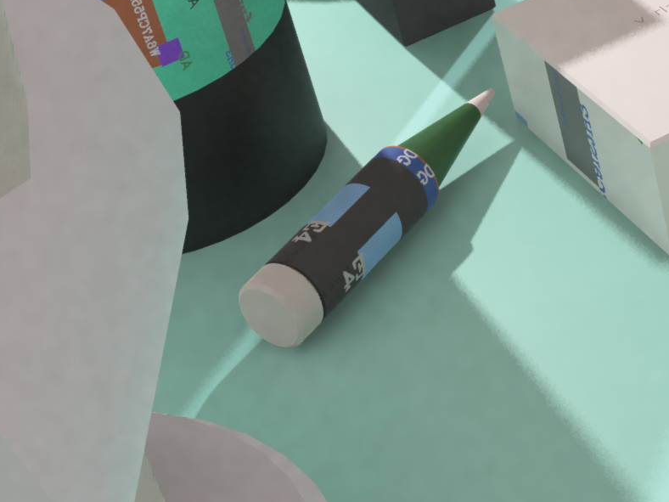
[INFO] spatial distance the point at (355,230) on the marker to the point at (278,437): 5.4 centimetres
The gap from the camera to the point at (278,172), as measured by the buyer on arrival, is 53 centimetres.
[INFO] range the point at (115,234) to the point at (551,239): 18.9 centimetres
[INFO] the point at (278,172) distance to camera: 53 centimetres
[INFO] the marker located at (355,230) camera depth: 48.7 centimetres
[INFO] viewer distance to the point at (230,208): 52.5 centimetres
